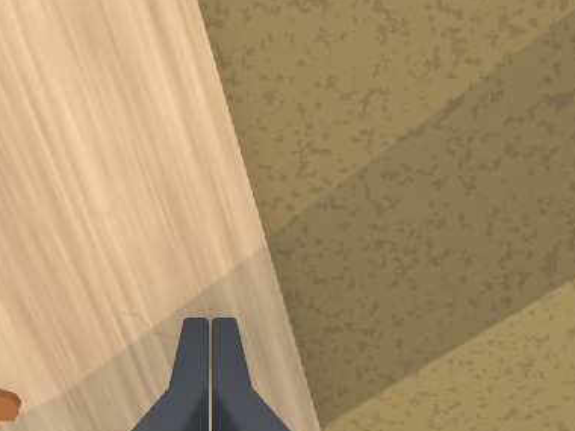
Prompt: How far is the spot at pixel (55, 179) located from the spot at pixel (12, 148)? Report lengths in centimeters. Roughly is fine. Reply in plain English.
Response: From the spot at pixel (55, 179) to the spot at pixel (12, 148) it is 1 centimetre.

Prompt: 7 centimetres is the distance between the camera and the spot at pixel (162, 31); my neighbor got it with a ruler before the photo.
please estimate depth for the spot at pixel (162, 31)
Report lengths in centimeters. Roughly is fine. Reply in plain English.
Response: The distance between the lens and the spot at pixel (162, 31) is 7 centimetres.

